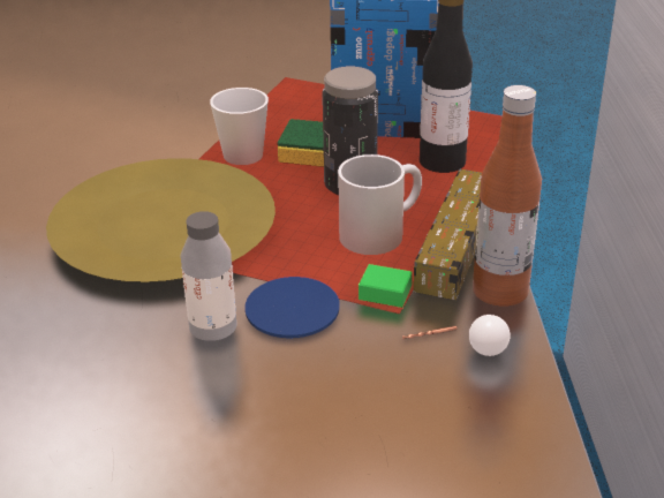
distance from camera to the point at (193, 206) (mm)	1218
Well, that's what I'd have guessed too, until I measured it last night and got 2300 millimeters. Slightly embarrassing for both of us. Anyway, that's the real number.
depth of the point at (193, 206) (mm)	2300
